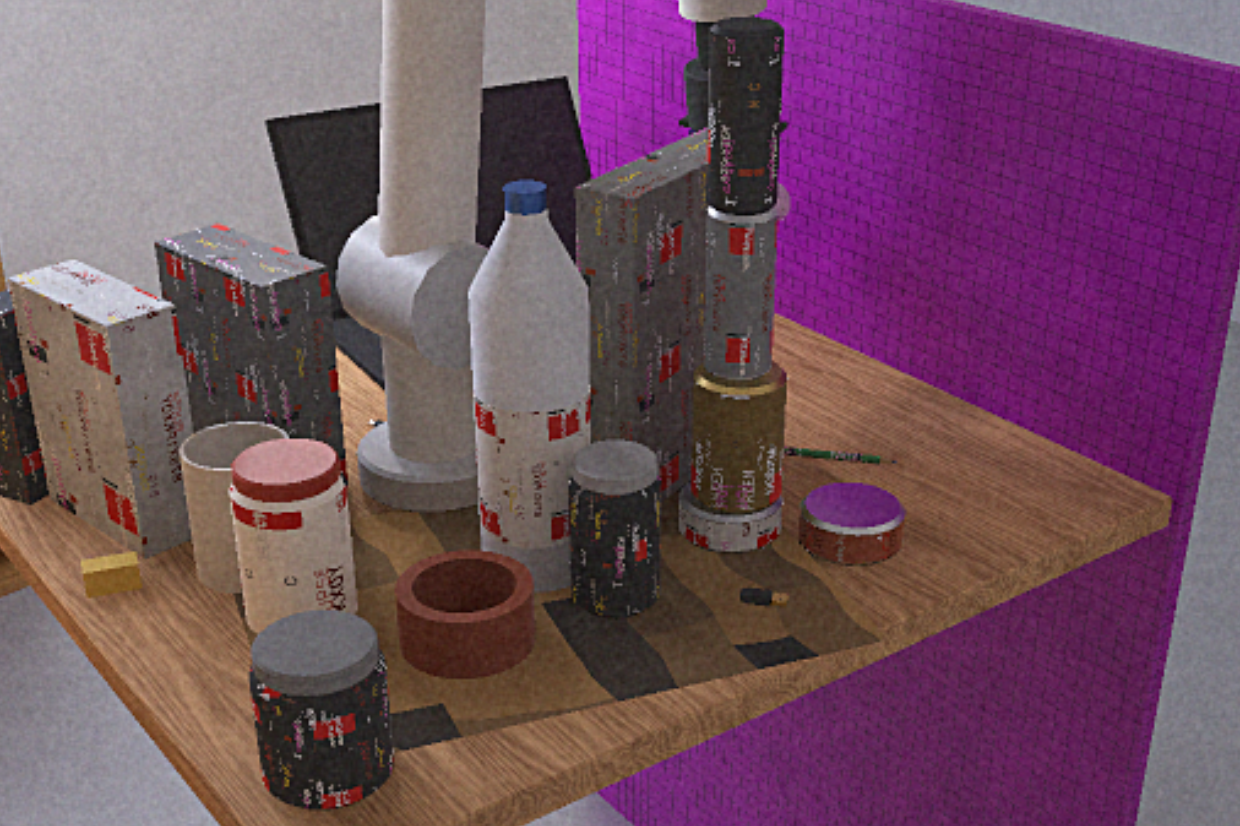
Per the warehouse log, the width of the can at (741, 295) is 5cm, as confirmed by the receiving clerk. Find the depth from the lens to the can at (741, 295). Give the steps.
Real size = 5.0 cm (given)
Opposite edges: (707, 293), (774, 294)
Size in pixels = sqrt((774 - 707)^2 + (294 - 293)^2) = 67 px
Focal length ≈ 1630 px
Distance = focal length * real size / size in pixels = 1630 * 5.0 / 67 = 121.6 cm
